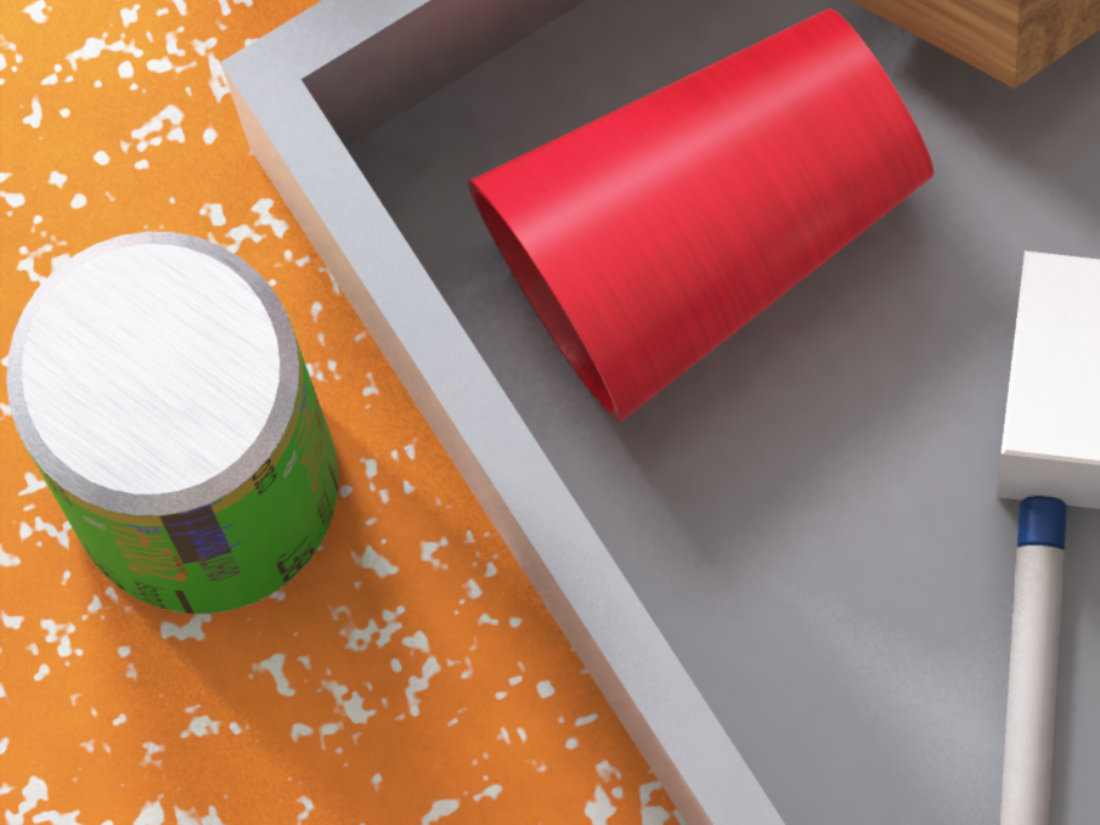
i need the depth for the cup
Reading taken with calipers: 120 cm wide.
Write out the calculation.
120 cm can't be right, so I'll go by the picture.
Physical size ≈ 5.7 cm
Endpoints: (649, 95), (776, 298)
Size in the image = √((776 − 649)² + (298 − 95)²) = 239 px
Focal length ≈ 6200 px
Depth = focal length × physical size / size in the image = 6200 × 5.7 / 239 = 147.9 cm
